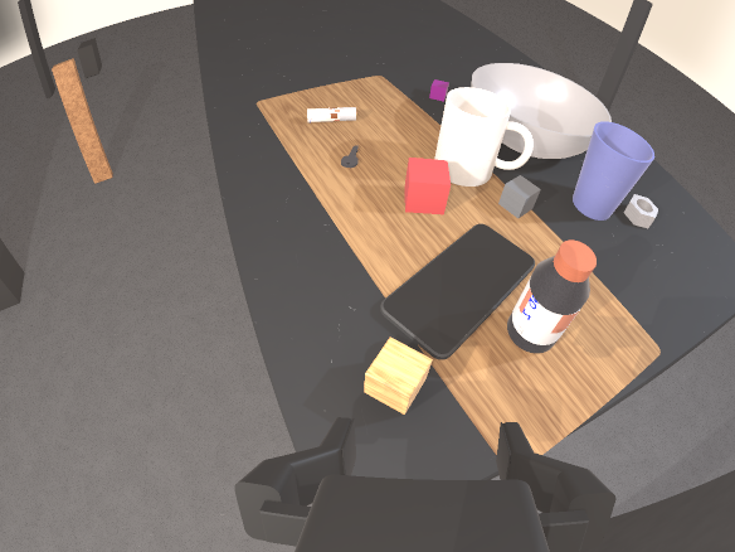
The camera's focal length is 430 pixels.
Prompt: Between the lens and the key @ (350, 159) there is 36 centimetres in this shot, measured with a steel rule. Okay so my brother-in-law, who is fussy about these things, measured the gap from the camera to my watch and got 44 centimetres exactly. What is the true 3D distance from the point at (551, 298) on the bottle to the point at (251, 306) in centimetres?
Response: 18 centimeters

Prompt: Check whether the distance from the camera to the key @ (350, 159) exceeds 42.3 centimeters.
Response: Nope

